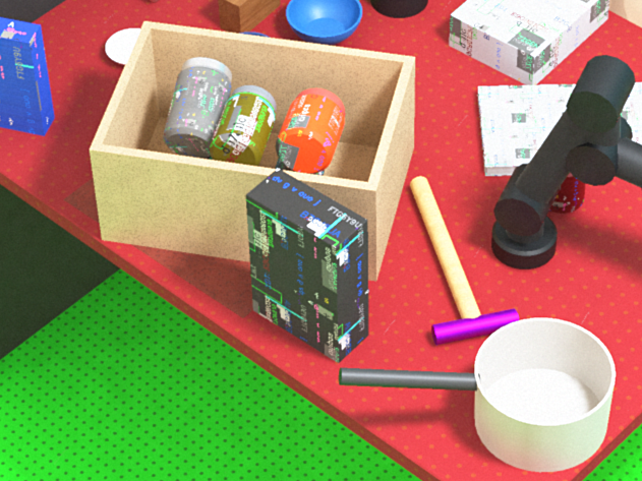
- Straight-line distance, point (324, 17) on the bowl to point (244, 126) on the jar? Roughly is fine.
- 0.4 metres
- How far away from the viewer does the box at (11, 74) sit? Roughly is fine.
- 3 metres
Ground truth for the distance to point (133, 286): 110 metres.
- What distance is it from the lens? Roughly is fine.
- Roughly 3.7 metres. The 110 metres figure must have the wrong number or unit.
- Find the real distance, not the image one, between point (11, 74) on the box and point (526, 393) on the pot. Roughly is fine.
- 0.9 metres
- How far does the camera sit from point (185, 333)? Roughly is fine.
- 3.7 metres
